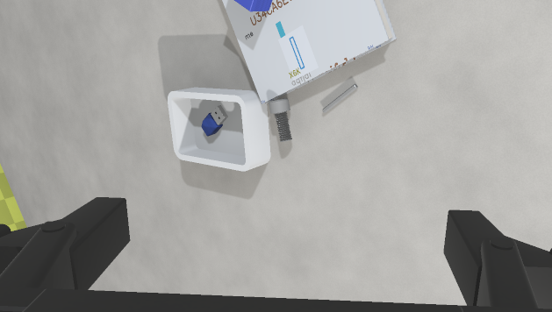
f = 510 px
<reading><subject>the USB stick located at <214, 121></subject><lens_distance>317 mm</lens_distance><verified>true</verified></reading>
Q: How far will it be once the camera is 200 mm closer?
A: 117 mm
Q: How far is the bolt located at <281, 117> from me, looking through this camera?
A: 279 mm
